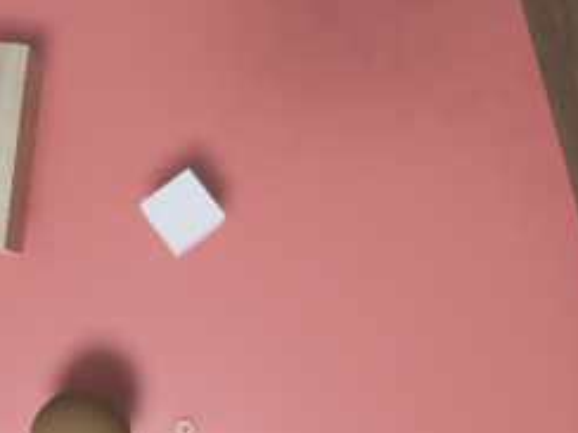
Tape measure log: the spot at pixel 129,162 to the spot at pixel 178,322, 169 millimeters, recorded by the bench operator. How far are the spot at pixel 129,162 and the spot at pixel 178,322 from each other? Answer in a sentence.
It comes to 169 millimeters.
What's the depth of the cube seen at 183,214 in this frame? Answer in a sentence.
The camera is 521 millimeters from the cube seen at 183,214.
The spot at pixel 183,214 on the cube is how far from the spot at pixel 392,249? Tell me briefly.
217 millimeters
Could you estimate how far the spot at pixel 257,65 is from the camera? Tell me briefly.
616 millimeters from the camera.
